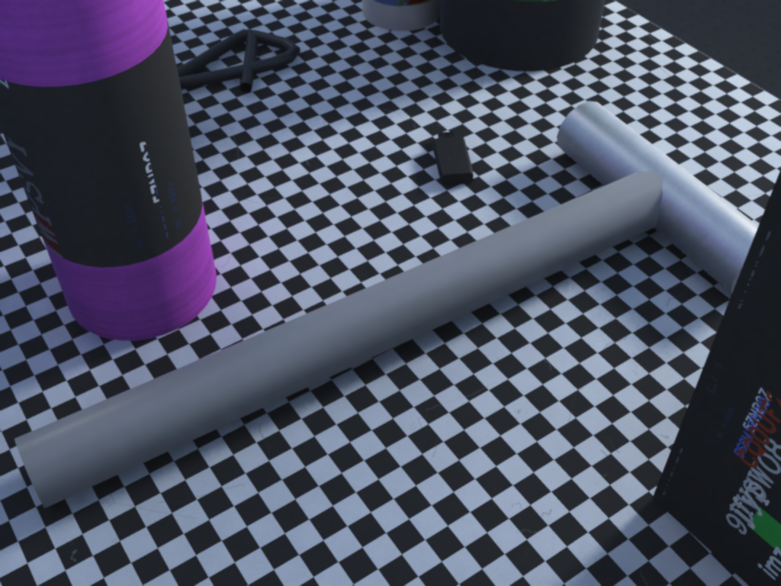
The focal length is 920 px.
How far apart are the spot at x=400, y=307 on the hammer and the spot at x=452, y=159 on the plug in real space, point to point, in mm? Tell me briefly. Just about 111 millimeters.
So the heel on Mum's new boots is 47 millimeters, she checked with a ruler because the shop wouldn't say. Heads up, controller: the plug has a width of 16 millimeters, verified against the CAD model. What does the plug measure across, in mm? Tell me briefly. From what you told me, 16 millimeters.
